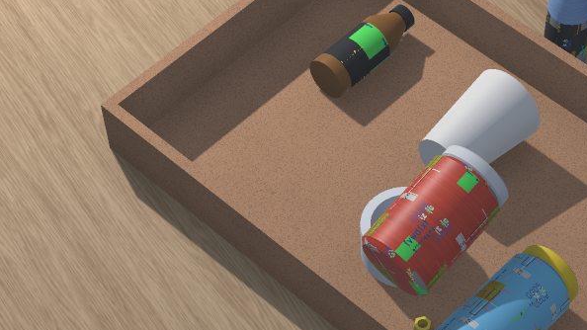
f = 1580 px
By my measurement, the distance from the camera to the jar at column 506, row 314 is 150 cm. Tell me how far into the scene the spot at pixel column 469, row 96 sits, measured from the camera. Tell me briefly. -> The depth is 166 cm.
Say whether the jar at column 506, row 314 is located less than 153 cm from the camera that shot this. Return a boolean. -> true
